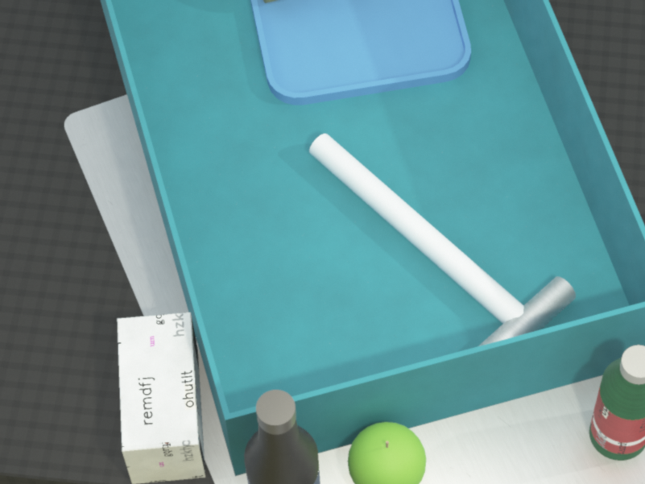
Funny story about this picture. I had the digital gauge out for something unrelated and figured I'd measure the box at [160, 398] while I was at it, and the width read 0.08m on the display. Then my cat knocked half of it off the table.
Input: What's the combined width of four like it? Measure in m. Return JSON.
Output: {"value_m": 0.32}
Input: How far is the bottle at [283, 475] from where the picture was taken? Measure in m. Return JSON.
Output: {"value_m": 1.68}
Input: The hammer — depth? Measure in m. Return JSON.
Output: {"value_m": 1.97}
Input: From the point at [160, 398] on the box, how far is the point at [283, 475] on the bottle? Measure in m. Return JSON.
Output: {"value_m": 0.2}
